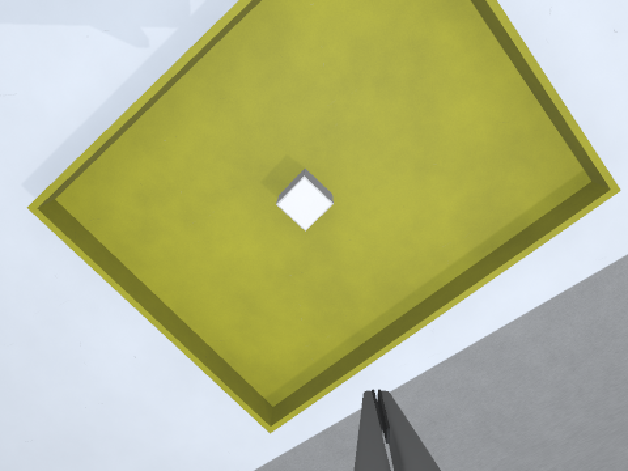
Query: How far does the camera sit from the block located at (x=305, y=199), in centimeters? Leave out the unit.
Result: 31.6
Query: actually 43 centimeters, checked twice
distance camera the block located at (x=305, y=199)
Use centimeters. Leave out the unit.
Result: 43
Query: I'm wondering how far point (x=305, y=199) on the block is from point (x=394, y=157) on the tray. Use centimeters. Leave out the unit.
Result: 9.5
